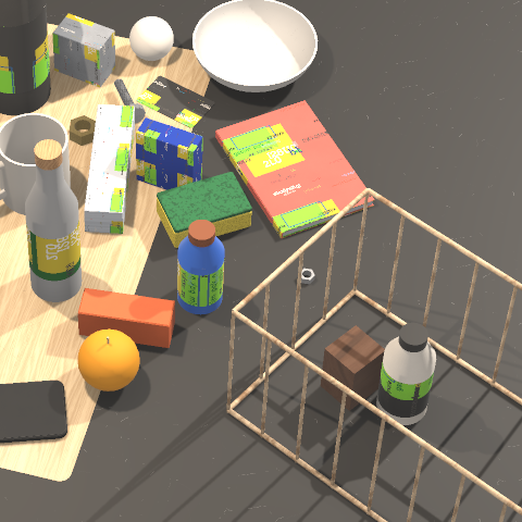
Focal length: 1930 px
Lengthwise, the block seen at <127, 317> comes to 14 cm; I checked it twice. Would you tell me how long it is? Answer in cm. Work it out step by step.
Actual size ≈ 14.0 cm (as stated)
No estimate is needed, so the answer is 14.0 cm.
